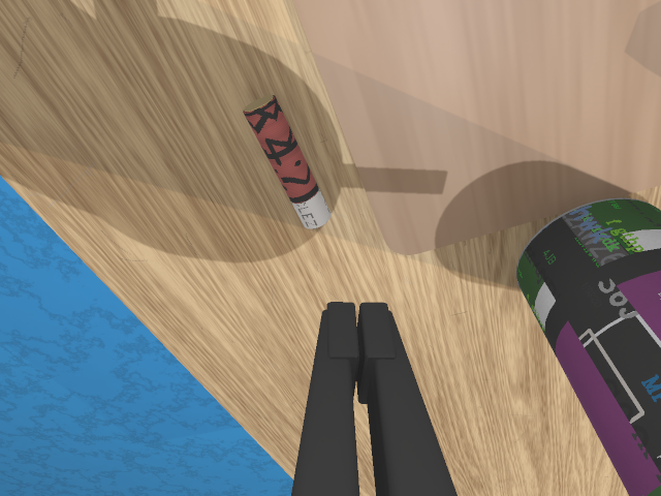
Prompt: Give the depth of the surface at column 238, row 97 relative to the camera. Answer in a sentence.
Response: The depth is 119 mm.

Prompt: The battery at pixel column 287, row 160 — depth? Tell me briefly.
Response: 120 mm.

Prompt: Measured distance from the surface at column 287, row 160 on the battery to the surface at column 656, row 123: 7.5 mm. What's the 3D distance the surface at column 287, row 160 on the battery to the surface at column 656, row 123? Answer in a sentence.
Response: It looks closer to 113 mm, so I'd double-check that 7.5 mm.

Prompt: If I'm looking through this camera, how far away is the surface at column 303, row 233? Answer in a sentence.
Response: Its depth is about 150 mm.

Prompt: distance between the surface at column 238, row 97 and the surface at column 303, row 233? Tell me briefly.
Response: 53 mm or so.

